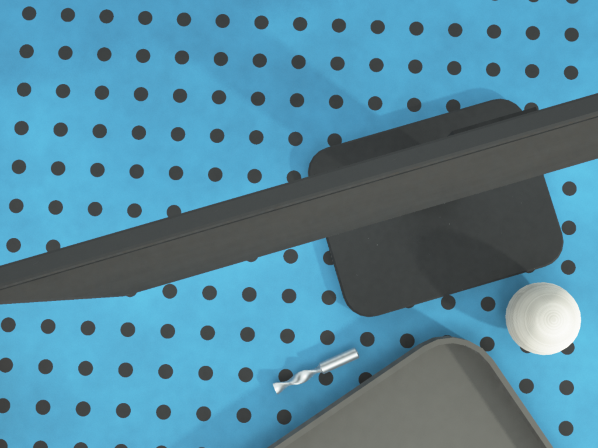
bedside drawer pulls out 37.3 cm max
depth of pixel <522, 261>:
76.9 cm.
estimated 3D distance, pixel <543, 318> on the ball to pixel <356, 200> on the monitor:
38.9 cm.
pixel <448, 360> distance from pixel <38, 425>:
39.8 cm.
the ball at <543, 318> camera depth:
71 cm.
